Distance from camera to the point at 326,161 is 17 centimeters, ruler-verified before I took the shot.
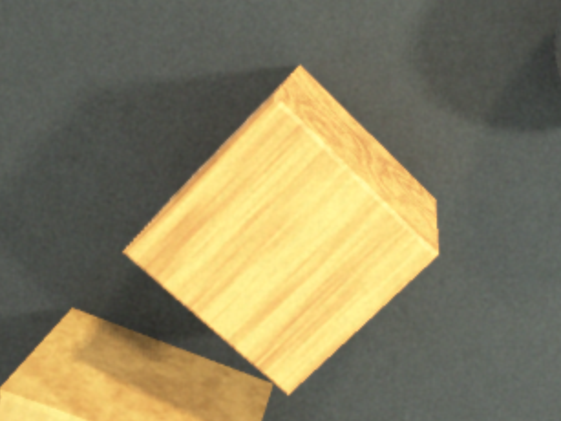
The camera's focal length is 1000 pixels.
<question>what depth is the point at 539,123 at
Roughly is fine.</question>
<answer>20 centimeters</answer>
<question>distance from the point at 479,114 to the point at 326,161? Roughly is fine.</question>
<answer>5 centimeters</answer>
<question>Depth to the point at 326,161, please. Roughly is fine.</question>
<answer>17 centimeters</answer>
